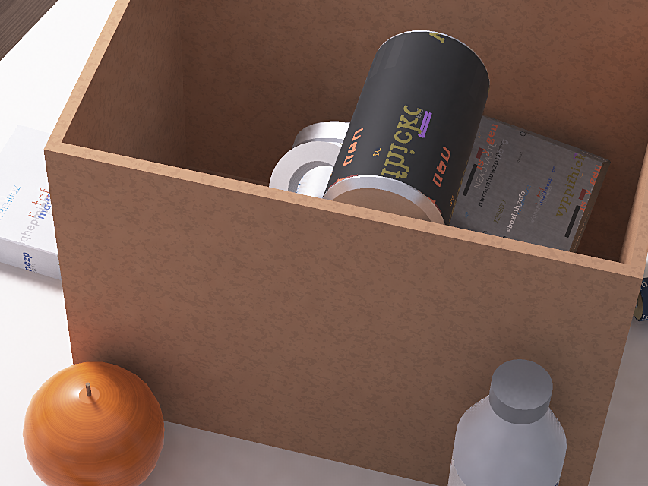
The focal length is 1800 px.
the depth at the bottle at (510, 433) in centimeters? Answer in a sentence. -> Along the camera's viewing axis, the bottle at (510, 433) is 88.7 cm out.
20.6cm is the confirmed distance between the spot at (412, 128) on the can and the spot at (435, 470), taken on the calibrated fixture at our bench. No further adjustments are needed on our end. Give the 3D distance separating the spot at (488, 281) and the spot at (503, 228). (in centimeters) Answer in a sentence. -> Between the spot at (488, 281) and the spot at (503, 228), the distance is 18.2 cm.
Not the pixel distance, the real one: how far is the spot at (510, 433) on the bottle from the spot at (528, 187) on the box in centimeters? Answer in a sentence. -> The 3D distance between the spot at (510, 433) on the bottle and the spot at (528, 187) on the box comes to 20.8 cm.
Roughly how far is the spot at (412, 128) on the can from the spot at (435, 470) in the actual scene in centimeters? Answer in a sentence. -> Measured in 3D, the distance from the spot at (412, 128) on the can to the spot at (435, 470) is 20.6 cm.
